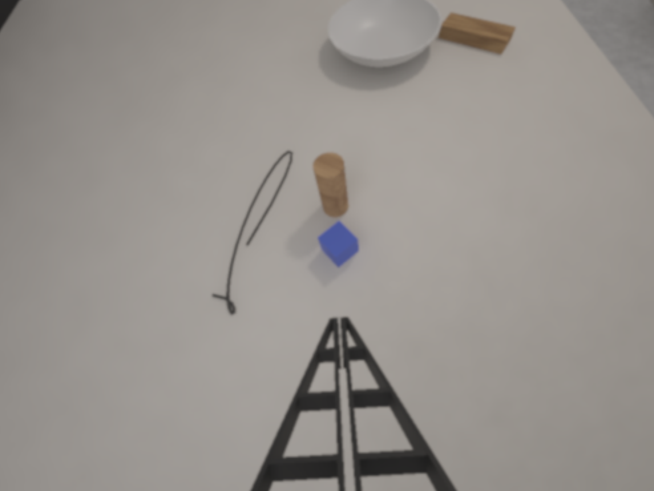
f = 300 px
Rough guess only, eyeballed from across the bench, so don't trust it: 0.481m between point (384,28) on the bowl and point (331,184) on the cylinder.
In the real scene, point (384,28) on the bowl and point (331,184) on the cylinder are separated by 0.398m, point to point.
